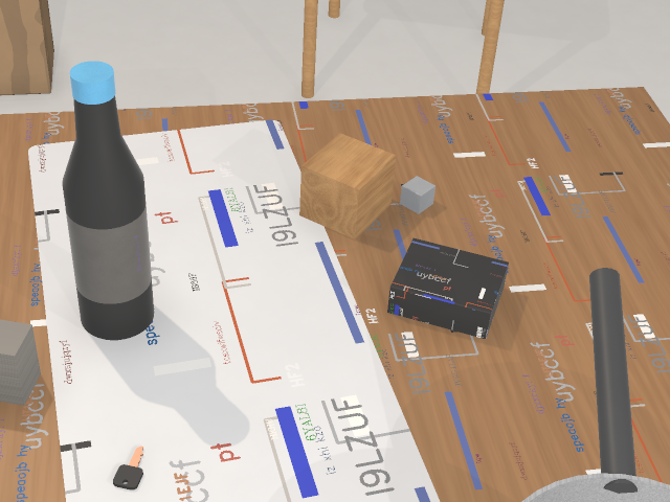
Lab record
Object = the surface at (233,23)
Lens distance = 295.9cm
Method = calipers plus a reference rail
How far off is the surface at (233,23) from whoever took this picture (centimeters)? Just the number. 295.9
